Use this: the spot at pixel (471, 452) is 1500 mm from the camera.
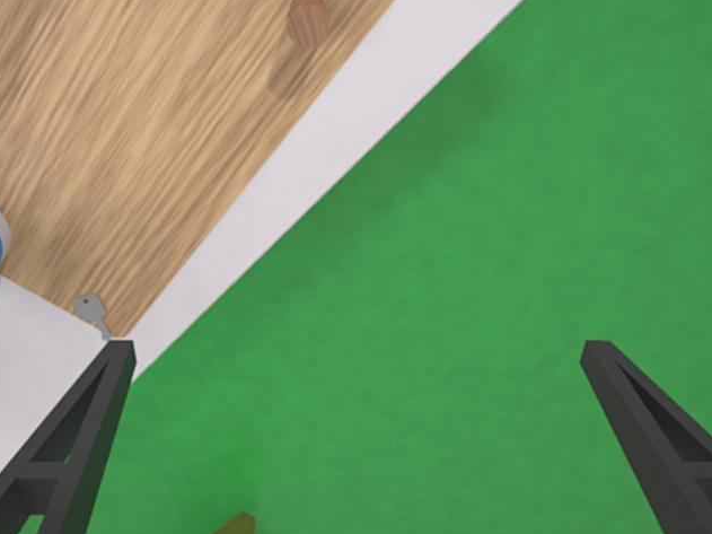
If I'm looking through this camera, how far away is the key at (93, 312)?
386 mm.

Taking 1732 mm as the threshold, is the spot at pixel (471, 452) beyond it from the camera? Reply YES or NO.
NO.

